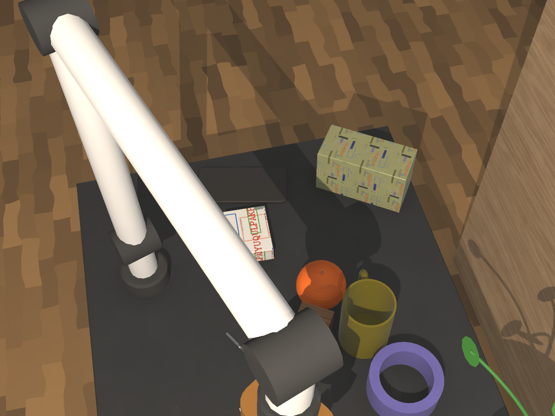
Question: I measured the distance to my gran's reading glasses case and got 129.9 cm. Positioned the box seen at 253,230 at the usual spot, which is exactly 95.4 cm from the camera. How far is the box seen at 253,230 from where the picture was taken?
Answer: 95.4 cm

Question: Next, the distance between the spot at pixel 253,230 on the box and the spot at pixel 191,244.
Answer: about 45.7 cm

